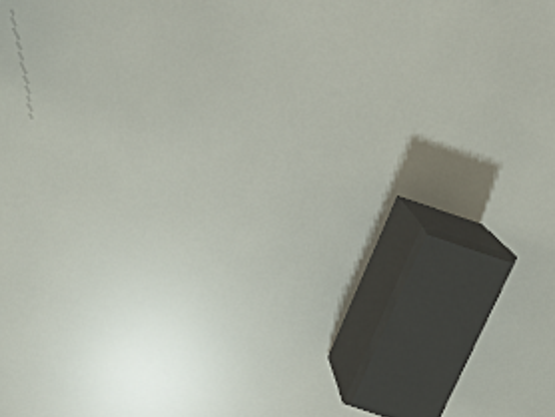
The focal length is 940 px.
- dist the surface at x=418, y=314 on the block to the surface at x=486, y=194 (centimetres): 4.1
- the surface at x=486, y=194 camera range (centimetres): 23.6
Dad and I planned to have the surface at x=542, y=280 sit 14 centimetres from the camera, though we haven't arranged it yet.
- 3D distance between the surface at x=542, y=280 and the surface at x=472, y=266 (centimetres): 4.1
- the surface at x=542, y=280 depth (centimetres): 24.3
